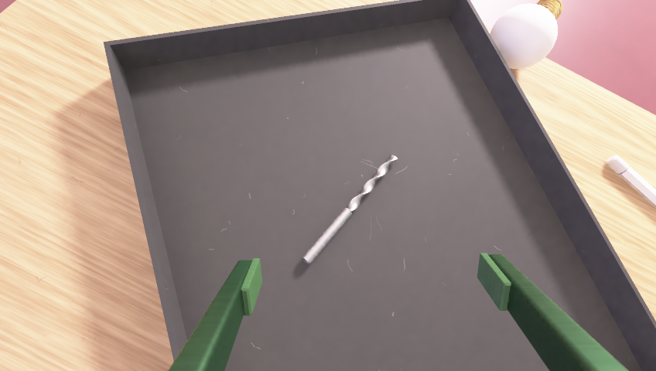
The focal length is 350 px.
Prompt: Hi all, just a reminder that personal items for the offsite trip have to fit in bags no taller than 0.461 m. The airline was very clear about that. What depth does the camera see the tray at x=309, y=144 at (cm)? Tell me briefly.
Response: About 18.4 cm from the camera.

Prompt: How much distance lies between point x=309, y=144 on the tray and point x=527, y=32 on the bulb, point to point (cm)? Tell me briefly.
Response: ~14.2 cm

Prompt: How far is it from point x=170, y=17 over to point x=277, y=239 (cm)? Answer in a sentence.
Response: It comes to 14.1 cm.

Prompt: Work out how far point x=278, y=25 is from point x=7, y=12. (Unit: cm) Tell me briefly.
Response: Close to 13.9 cm.

